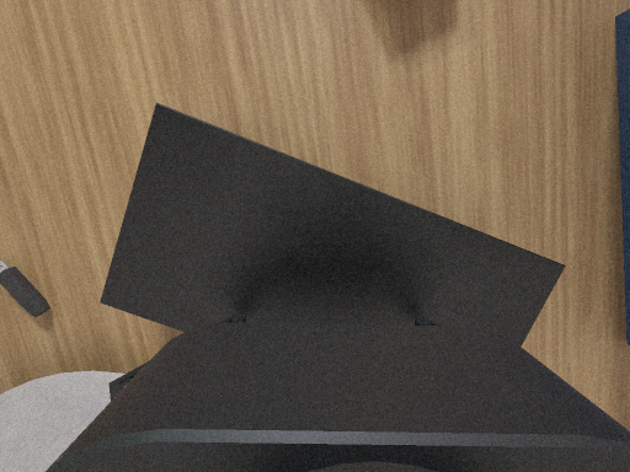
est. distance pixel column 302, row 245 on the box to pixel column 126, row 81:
156 millimetres.
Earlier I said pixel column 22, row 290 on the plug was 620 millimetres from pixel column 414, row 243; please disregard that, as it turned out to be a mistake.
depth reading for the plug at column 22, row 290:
206 millimetres.
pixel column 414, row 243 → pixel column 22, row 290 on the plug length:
255 millimetres.
